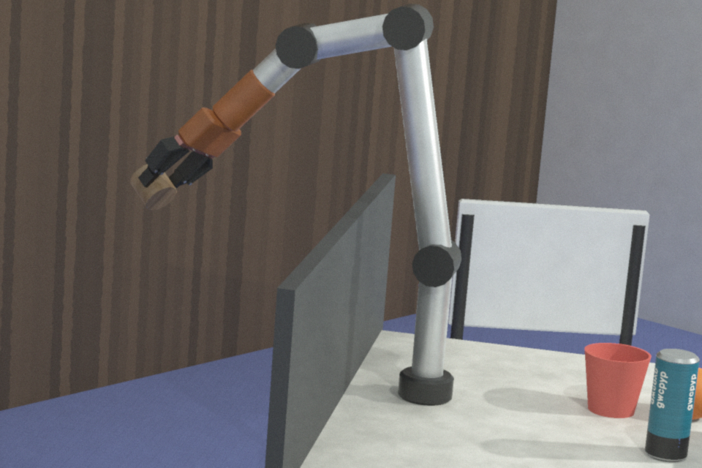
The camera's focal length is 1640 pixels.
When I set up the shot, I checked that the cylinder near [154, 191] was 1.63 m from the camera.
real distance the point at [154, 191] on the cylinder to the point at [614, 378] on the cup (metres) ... 0.49
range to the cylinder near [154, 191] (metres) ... 1.63
